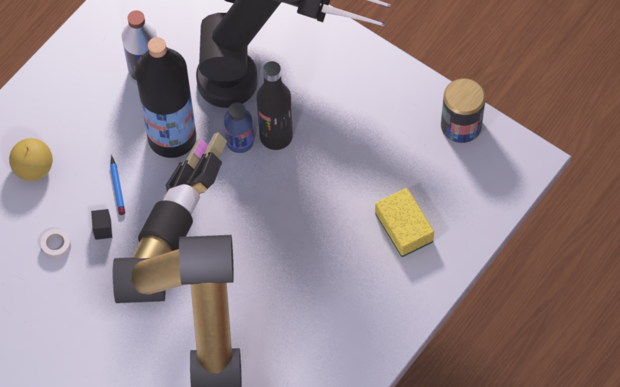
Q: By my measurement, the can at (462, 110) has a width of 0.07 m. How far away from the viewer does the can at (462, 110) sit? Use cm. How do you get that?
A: Actual span ≈ 7.0 cm (as stated)
Edges: (442, 108), (483, 113)
Span in the image = √((483 - 442)² + (113 - 108)²) = 41 px
Focal length ≈ 1860 px
Distance from the camera = focal length × actual span / span in the image = 1860 × 7.0 / 41 = 317.6 cm
